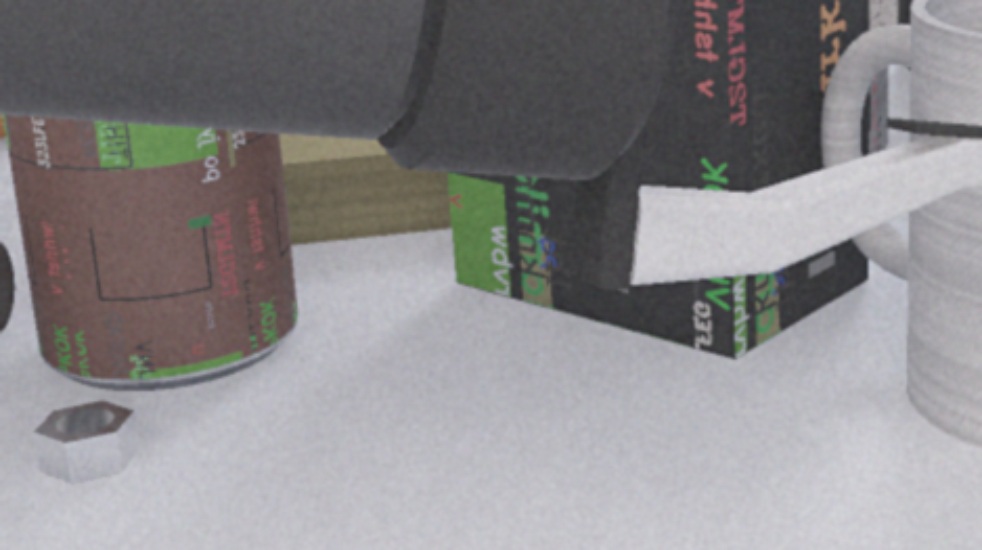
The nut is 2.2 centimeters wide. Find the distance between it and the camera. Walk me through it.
Physical size ~ 2.2 cm (from the question)
Opposite edges: (36, 452), (136, 431)
Apparent size = sqrt((136 - 36)**2 + (452 - 431)**2) = 102 px
Focal length ~ 1740 px
Depth = focal length * physical size / apparent size = 1740 * 2.2 / 102 = 37.5 cm
